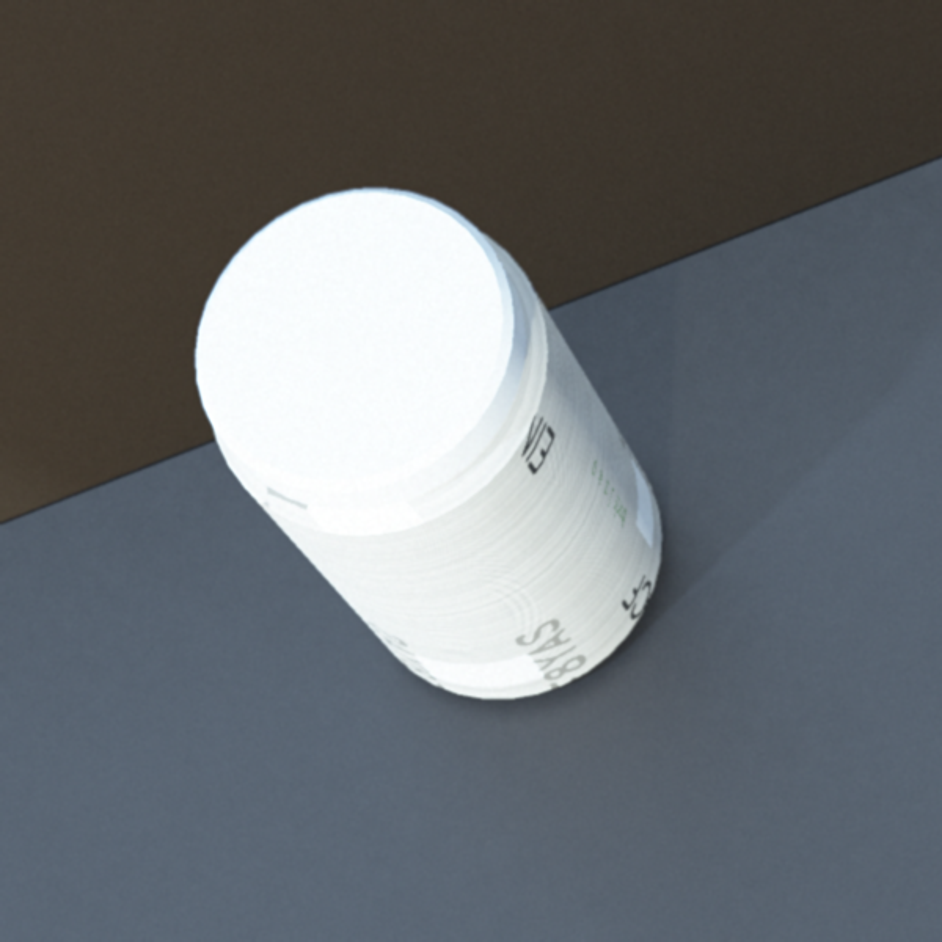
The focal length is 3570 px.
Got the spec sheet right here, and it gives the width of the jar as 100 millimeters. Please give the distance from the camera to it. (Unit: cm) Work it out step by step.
Real size ≈ 10.0 cm (given)
Edge pixels: (308, 555), (557, 333)
Size in pixels = √((557 − 308)² + (555 − 333)²) = 334 px
Depth = focal length × real size ÷ size in pixels = 3570 × 10.0 ÷ 334 = 106.9 cm
